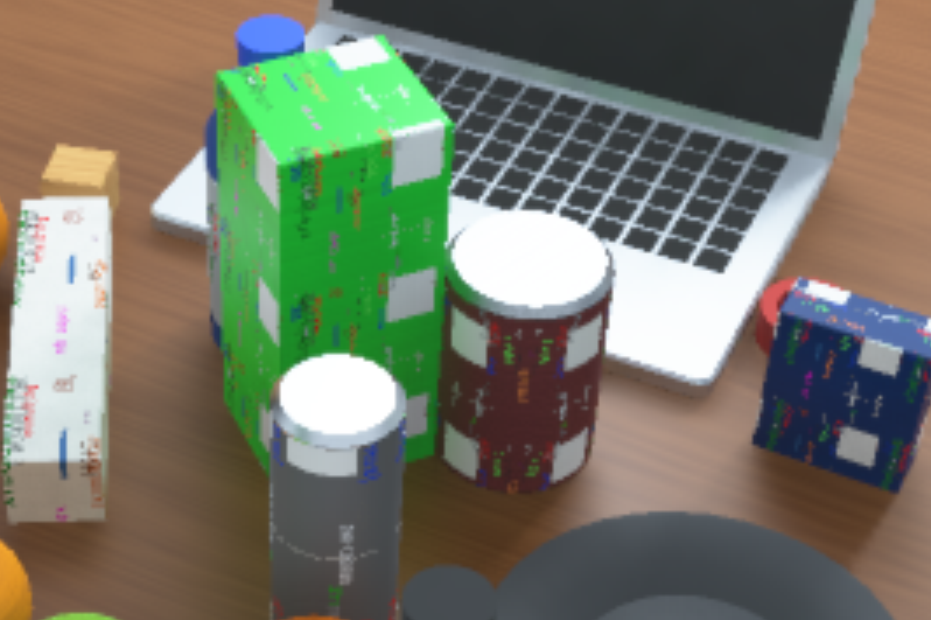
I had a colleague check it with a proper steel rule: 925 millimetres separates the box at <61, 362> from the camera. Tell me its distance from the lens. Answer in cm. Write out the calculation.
Depth = 92.5 cm (given)
No estimate is needed, so the answer is 92.5 cm.
